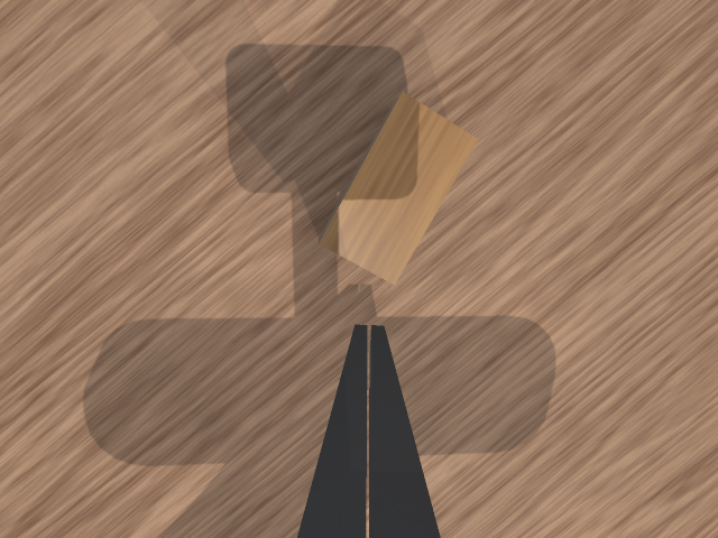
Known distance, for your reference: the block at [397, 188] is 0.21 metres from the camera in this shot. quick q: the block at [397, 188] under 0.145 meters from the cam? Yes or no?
No.
